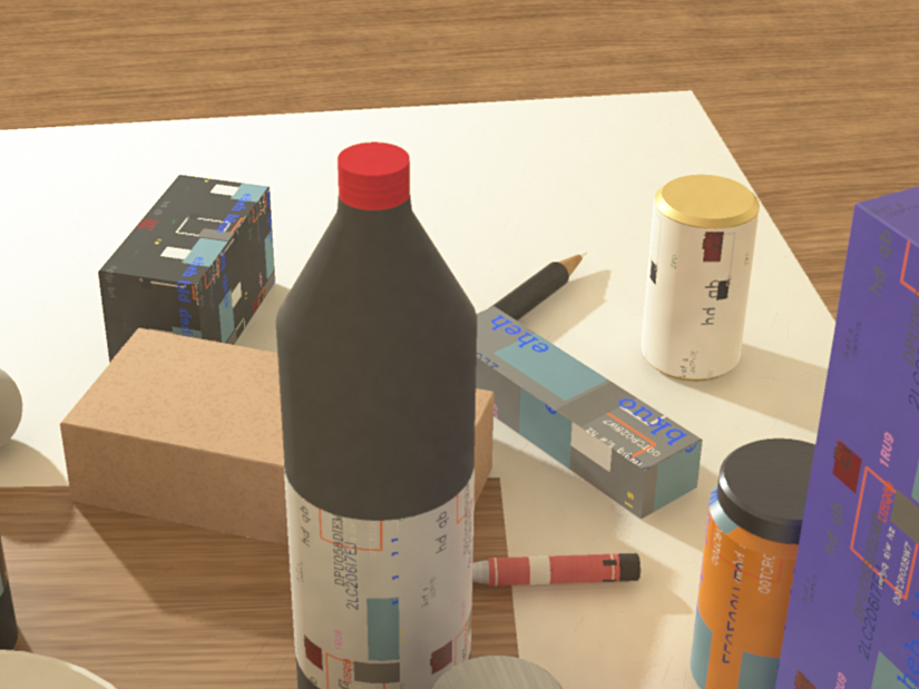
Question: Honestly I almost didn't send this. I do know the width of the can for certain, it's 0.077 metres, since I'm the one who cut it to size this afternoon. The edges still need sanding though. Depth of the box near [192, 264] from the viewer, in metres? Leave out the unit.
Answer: 1.286

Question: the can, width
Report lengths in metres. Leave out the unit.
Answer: 0.077

